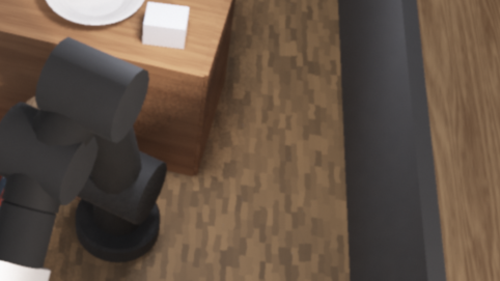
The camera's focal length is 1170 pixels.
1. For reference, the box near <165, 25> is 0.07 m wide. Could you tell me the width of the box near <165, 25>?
You said it's 0.07 m.
